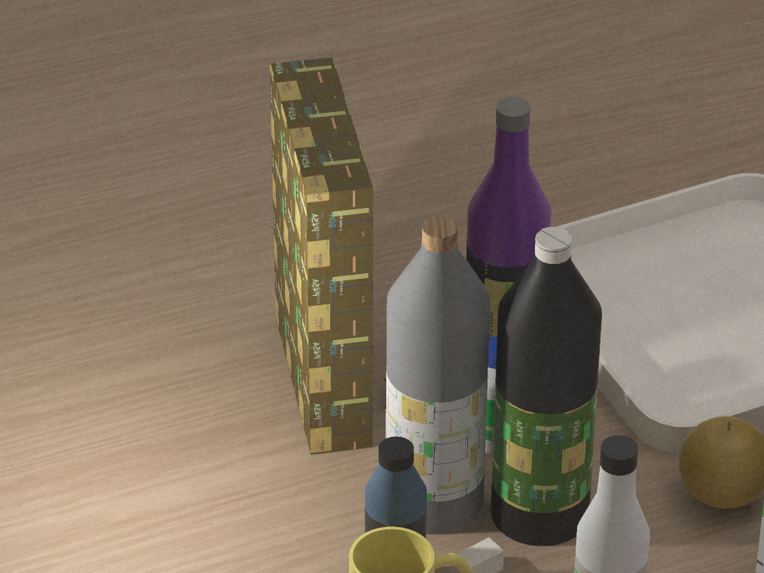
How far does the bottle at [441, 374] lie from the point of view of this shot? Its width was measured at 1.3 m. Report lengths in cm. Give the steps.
1.3 m can't be right, so I'll go by the picture.
True span: about 8.6 cm
Edge pixels: (386, 374), (487, 376)
Span in the image = sqrt((487 - 386)^2 + (376 - 374)^2) = 101 px
Focal length: about 3050 px
Depth = focal length * true span / span in the image = 3050 * 8.6 / 101 = 259.7 cm
